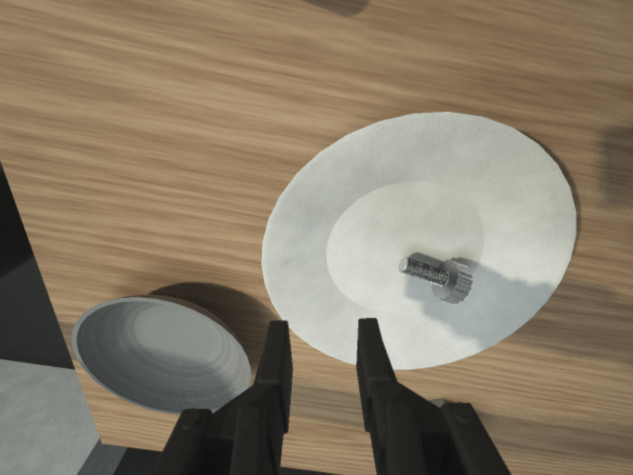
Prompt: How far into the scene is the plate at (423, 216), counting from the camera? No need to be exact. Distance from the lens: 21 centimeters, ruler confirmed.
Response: 21 centimeters

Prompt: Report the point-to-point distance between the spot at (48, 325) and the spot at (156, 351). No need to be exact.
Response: 170 centimeters

